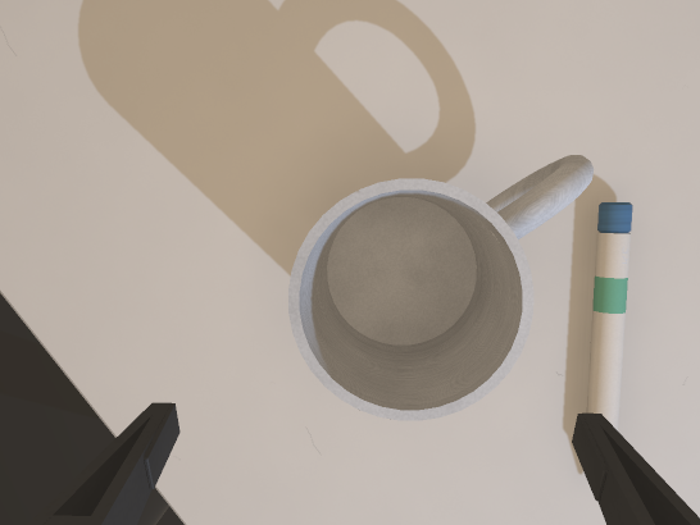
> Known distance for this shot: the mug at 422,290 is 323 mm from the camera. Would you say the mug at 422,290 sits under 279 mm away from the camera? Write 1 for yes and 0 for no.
0
